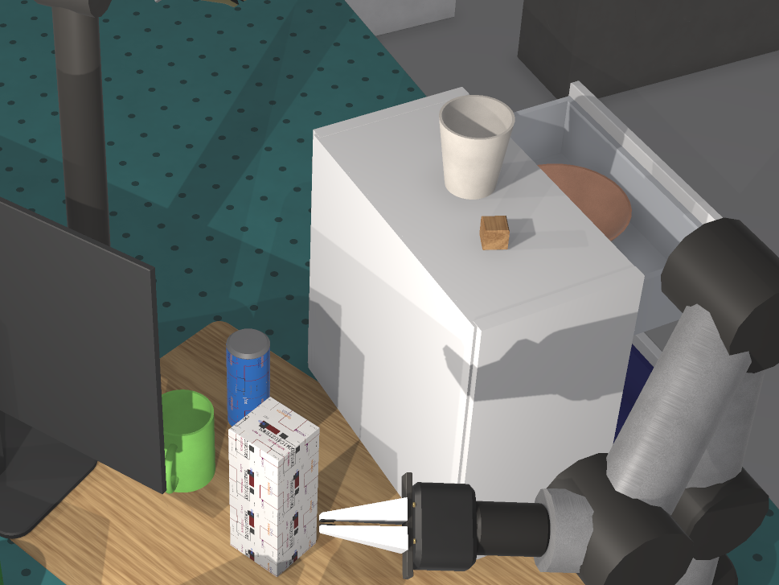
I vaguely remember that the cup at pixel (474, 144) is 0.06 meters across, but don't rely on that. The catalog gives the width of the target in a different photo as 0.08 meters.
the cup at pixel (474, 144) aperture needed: 0.07 meters
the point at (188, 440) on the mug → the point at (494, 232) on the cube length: 0.45 meters
